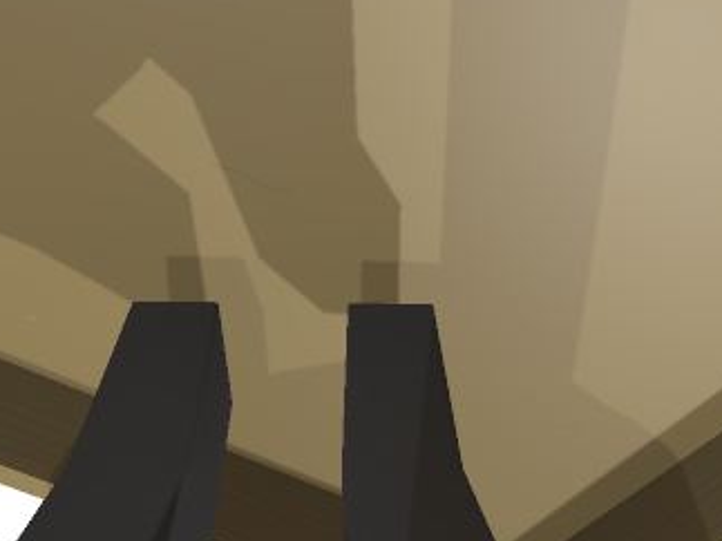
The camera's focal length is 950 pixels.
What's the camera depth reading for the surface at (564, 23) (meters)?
about 0.095 m

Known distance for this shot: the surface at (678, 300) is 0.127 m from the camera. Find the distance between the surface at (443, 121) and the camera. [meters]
about 0.109 m

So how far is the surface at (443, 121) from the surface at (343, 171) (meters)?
about 0.014 m

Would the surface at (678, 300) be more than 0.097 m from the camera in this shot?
yep

